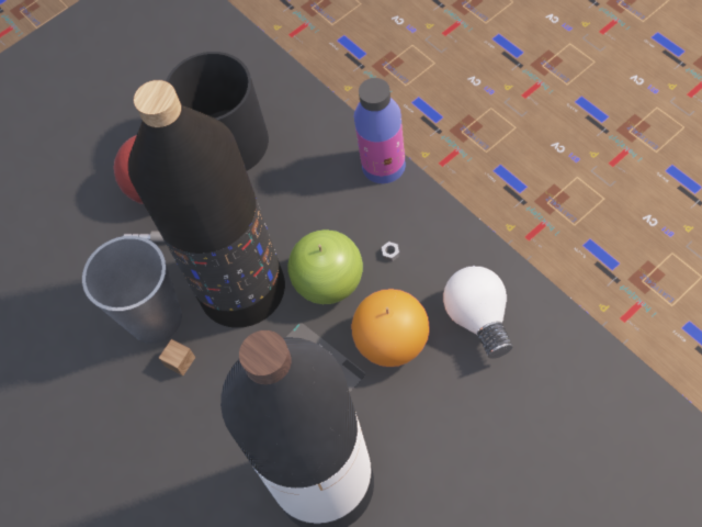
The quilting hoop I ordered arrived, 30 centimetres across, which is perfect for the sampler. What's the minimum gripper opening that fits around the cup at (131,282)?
10.9 centimetres

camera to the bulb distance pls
88.1 centimetres

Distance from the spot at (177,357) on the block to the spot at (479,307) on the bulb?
29 centimetres

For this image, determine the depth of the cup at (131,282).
93.2 centimetres

